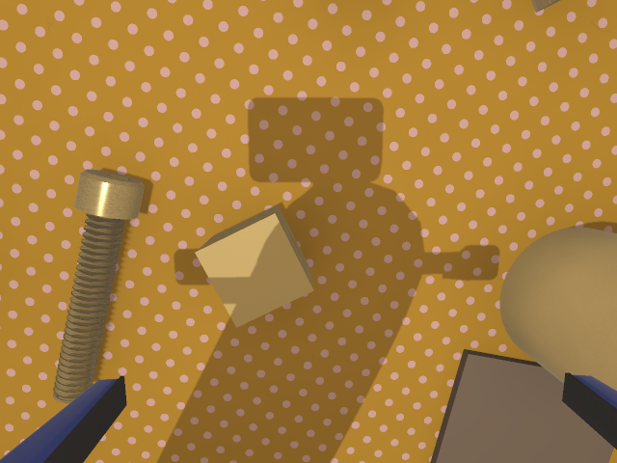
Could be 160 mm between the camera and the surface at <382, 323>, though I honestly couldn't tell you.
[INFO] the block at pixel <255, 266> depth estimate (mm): 149
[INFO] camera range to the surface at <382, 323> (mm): 193
